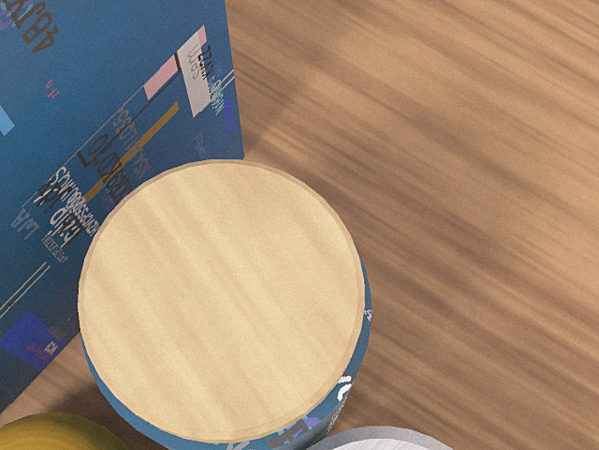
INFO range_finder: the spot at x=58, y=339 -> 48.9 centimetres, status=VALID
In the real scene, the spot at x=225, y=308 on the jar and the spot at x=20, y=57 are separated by 10.1 centimetres, point to point.
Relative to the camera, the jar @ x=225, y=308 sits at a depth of 31.9 centimetres.
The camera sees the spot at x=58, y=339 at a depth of 48.9 centimetres.
